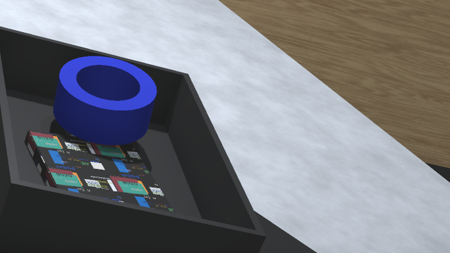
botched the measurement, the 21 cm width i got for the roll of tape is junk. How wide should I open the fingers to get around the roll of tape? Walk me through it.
Depth ≈ 126.4 cm
Opposite edges: (56, 90), (151, 111)
Apparent span = √((151 - 56)² + (111 - 90)²) = 97 px
Focal length ≈ 1100 px
Actual span = depth · apparent span / focal length = 126.4 · 97 / 1100 = 11.1 cm
